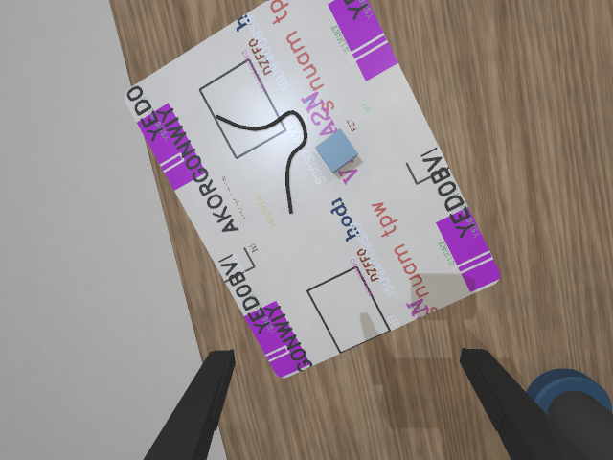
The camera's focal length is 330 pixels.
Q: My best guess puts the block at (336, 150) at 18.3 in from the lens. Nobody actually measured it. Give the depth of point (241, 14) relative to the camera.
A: That's 15.5 in.
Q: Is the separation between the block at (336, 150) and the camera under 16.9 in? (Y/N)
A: Y.
